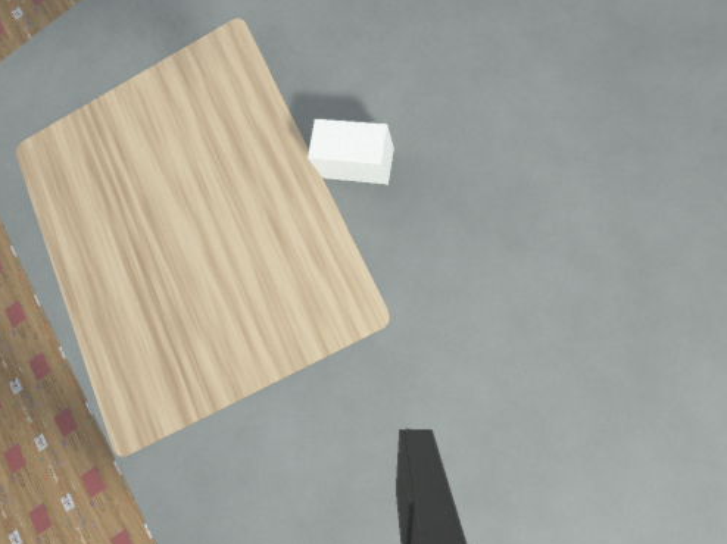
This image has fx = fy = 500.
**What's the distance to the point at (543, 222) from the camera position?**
347mm

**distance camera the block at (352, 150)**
330mm

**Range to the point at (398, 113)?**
375mm

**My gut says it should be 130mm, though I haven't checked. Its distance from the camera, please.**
375mm

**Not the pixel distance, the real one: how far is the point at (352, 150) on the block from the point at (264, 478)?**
234mm

